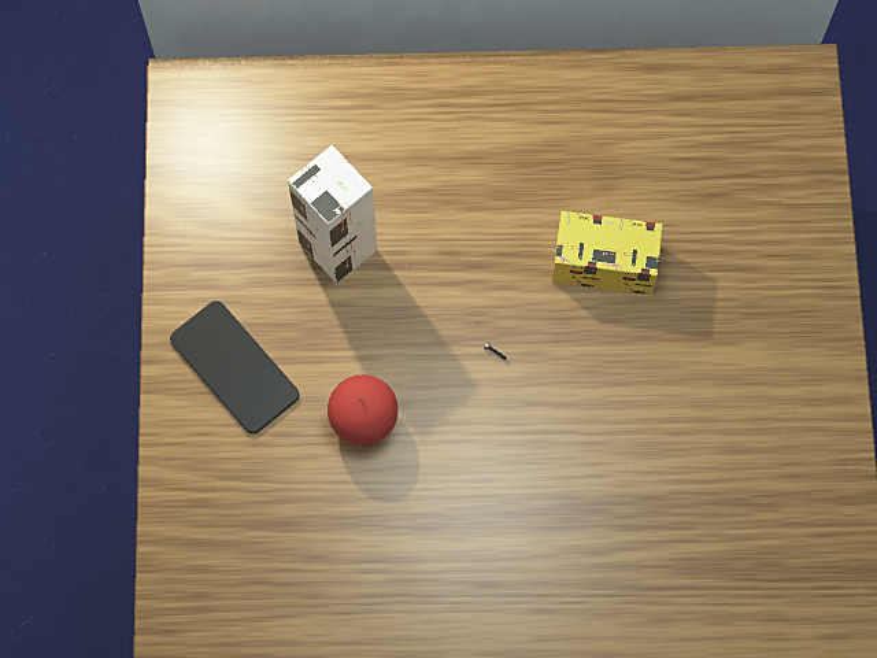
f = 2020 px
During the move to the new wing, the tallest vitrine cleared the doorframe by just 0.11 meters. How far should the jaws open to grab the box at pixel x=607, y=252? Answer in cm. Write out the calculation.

Distance: about 235.8 cm
Edge pixels: (556, 246), (658, 259)
Size in pixels = sqrt((658 - 556)^2 + (259 - 246)^2) = 103 px
Real size = distance * size in pixels / focal length = 235.8 * 103 / 2020 = 12.0 cm
